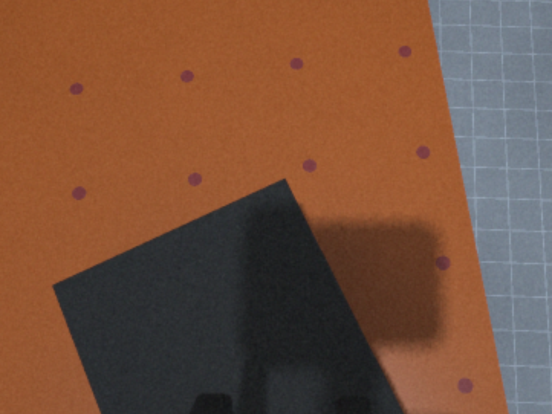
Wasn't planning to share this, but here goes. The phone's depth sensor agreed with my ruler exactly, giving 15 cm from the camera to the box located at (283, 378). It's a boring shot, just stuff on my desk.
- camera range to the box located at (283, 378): 15 cm
